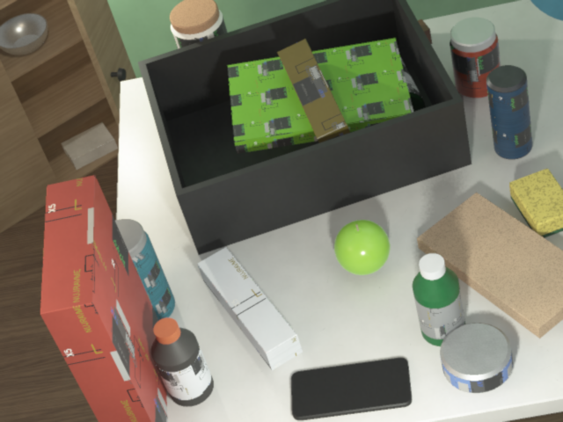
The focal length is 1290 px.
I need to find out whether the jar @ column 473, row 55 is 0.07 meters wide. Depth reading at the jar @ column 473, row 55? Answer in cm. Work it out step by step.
Physical size ≈ 6.7 cm
Endpoints: (452, 60), (499, 55)
Size in the image = √((499 − 452)² + (60 − 55)²) = 47 px
Depth = focal length × physical size ÷ size in the image = 1290 × 6.7 ÷ 47 = 183.9 cm
